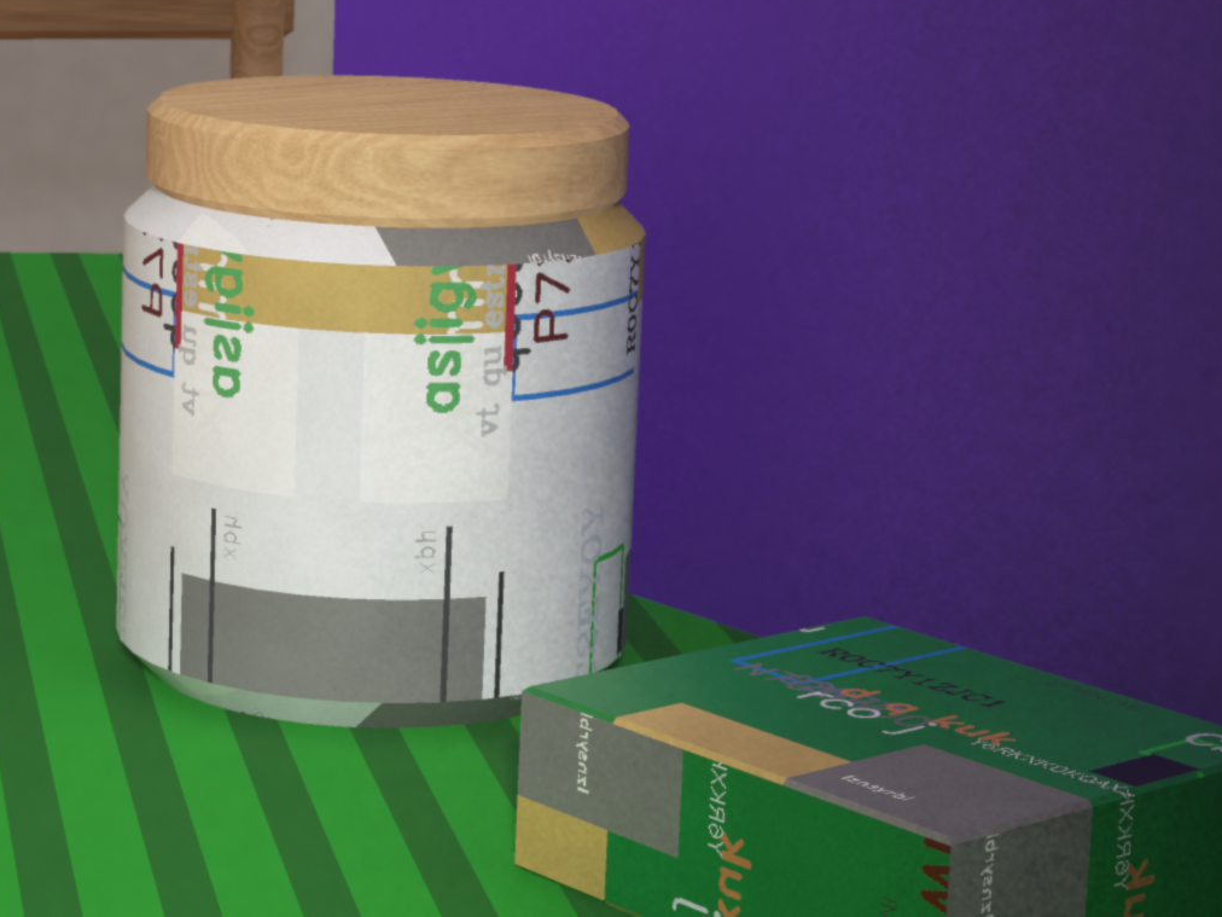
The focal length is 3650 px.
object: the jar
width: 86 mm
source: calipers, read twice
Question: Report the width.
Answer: 86 mm

